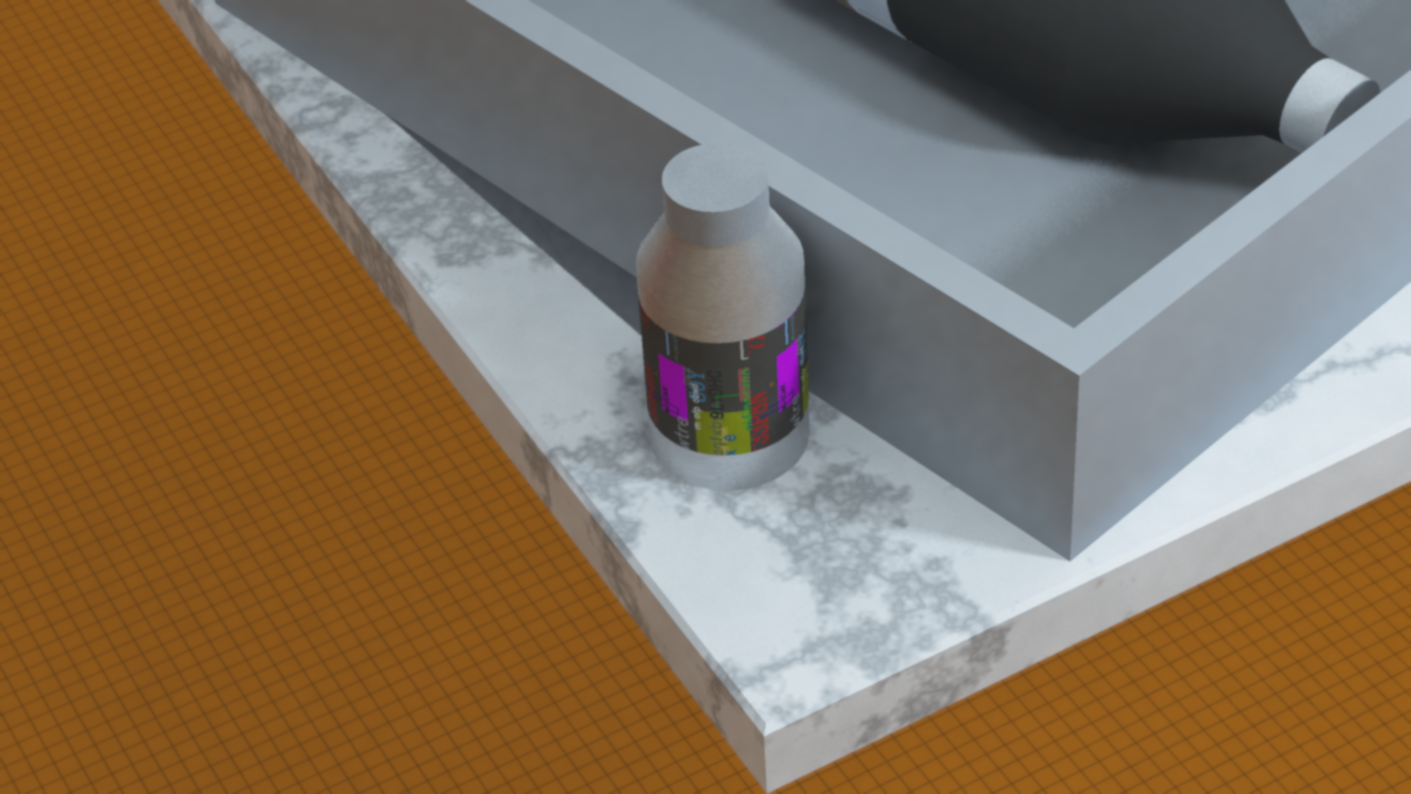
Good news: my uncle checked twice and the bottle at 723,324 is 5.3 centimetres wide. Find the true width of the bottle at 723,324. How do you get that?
True size ≈ 5.3 cm (given)
There's nothing to calculate: the width is 5.3 cm.
